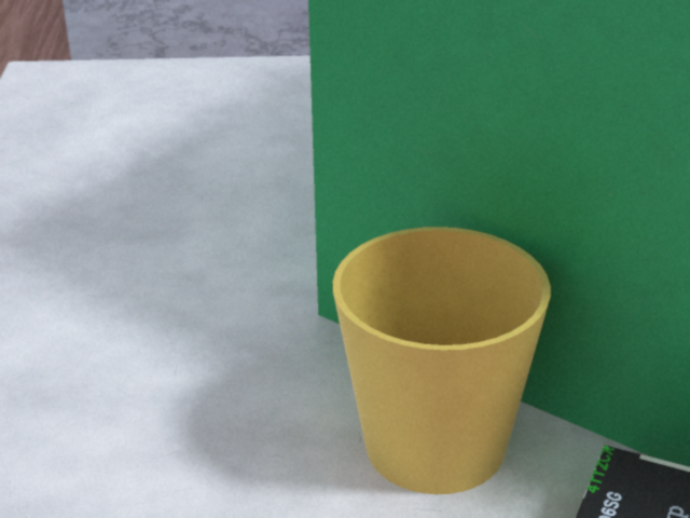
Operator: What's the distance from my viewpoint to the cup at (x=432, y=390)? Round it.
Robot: In camera coordinates, the cup at (x=432, y=390) has a depth of 50 cm.
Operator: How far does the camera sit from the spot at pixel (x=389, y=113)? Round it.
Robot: The distance between the lens and the spot at pixel (x=389, y=113) is 56 cm.
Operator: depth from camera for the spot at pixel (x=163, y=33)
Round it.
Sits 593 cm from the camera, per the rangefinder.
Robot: The z-distance from the camera to the spot at pixel (x=163, y=33) is 593 cm.
